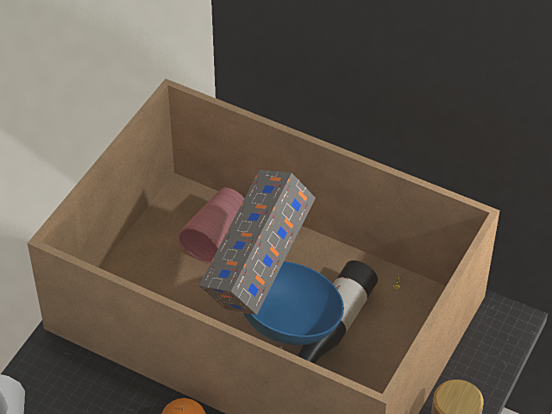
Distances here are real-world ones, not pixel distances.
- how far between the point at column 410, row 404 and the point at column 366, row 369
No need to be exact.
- 15 centimetres
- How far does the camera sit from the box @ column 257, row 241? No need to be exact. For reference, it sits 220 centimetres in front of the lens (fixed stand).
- 220 centimetres
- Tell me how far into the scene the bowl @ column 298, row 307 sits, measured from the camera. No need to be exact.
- 234 centimetres
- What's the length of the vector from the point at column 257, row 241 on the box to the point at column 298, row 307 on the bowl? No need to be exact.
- 18 centimetres
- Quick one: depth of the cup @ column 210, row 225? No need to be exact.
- 242 centimetres
